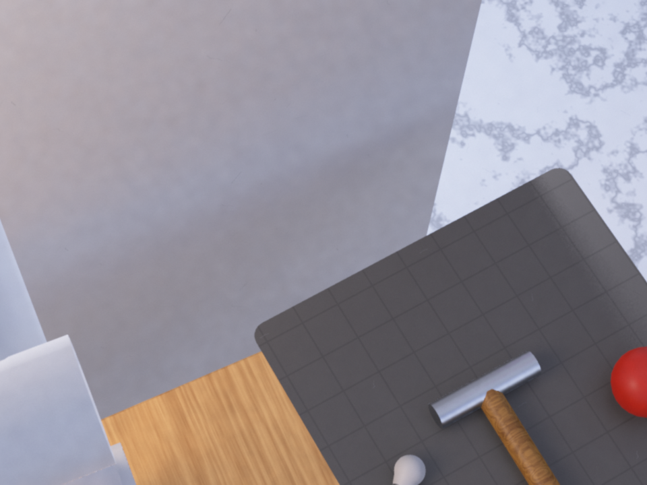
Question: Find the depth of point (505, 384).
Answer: 1378 millimeters.

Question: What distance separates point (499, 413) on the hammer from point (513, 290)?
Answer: 137 millimeters.

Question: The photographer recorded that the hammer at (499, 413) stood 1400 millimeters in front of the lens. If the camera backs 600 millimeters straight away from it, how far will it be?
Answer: 2000 millimeters.

